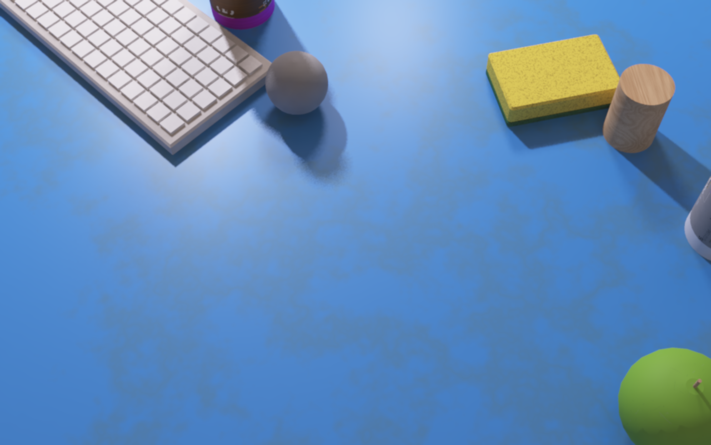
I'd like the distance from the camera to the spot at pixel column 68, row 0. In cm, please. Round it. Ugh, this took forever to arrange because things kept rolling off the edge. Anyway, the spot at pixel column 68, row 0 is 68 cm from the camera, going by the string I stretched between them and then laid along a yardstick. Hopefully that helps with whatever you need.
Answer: 68
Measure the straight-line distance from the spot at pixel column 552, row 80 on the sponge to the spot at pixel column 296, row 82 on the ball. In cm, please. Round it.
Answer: 18
